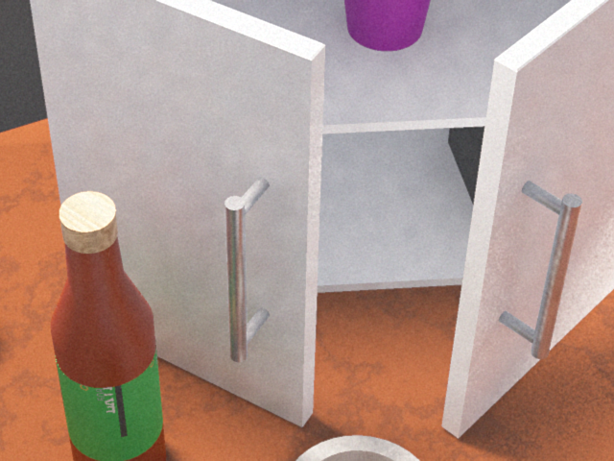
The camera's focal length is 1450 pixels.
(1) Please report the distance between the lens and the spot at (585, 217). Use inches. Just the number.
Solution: 36.2
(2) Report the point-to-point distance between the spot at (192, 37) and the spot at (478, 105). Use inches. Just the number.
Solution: 9.7
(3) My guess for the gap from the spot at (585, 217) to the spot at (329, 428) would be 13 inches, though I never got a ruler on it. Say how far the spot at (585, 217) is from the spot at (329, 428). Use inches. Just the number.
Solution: 8.6
